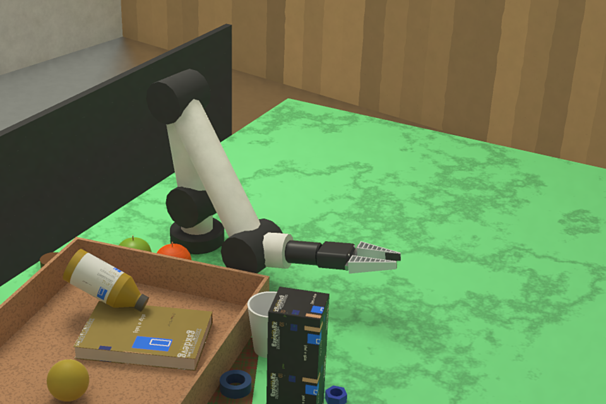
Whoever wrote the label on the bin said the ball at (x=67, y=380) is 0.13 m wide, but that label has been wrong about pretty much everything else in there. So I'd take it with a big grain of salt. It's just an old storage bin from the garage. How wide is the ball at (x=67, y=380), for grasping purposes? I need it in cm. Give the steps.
Depth: about 154.3 cm
Endpoints: (52, 395), (83, 365)
Size in pixels = sqrt((83 - 52)^2 + (395 - 365)^2) = 43 px
Focal length: about 970 px
Actual size = depth * size in pixels / focal length = 154.3 * 43 / 970 = 6.8 cm
